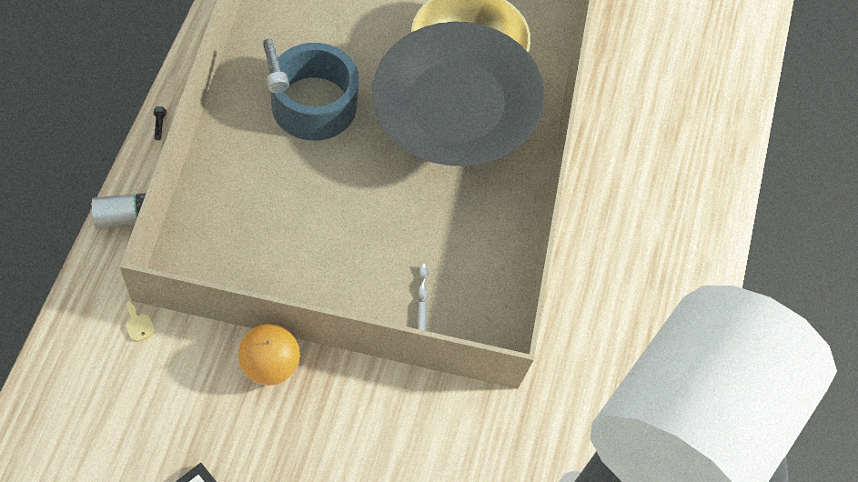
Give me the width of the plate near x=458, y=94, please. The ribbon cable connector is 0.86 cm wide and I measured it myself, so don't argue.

17.9 cm

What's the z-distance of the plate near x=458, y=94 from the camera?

107.8 cm

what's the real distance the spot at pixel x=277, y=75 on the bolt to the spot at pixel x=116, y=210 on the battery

22 cm

